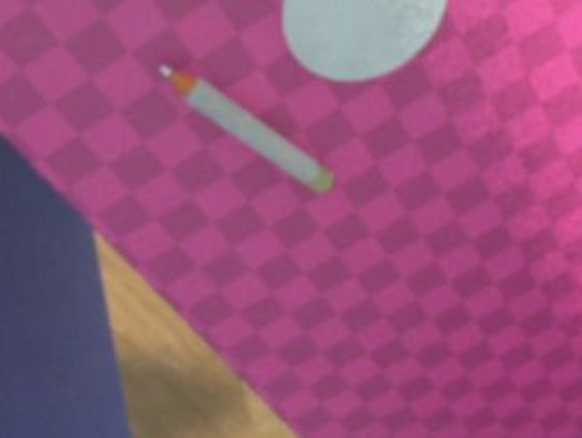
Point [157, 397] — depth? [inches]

84.2

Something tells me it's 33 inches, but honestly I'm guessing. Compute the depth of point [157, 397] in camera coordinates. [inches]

84.2

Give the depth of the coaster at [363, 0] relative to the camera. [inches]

21.4

